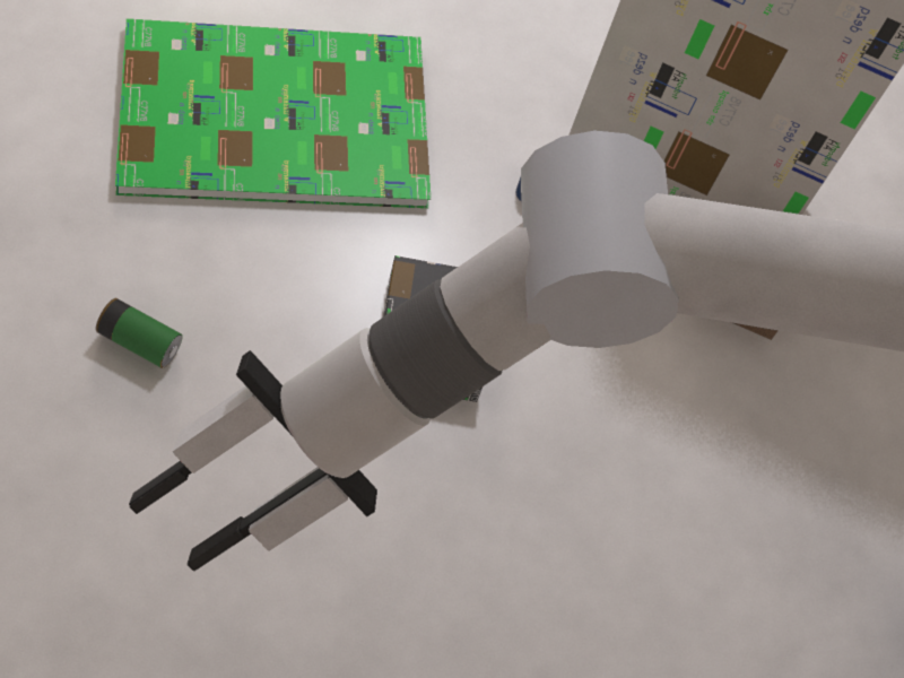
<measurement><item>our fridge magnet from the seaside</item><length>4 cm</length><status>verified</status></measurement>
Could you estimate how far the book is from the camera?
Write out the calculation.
Actual size ≈ 22.0 cm
Edges: (121, 106), (426, 125)
Apparent size = √((426 - 121)² + (125 - 106)²) = 306 px
Focal length ≈ 1410 px
Distance from the camera = focal length · actual size / apparent size = 1410 · 22.0 / 306 = 101.4 cm
